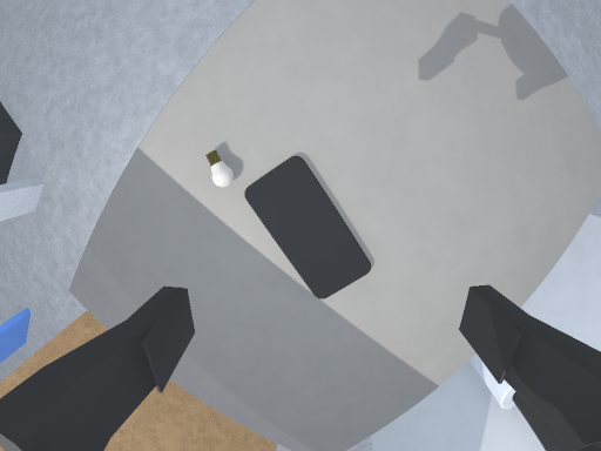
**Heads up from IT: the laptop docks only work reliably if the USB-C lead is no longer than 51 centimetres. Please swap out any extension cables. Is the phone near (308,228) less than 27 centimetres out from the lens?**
No

